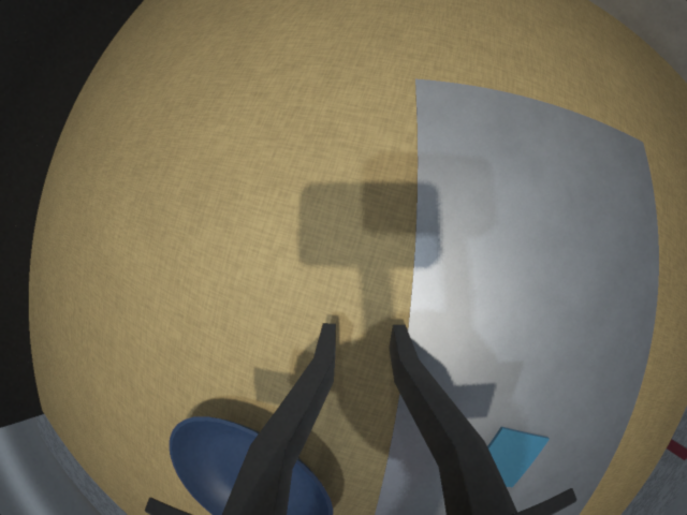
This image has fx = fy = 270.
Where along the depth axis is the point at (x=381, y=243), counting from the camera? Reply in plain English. Looks like 14.1 cm.
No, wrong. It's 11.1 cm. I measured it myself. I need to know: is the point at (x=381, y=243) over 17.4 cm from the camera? no
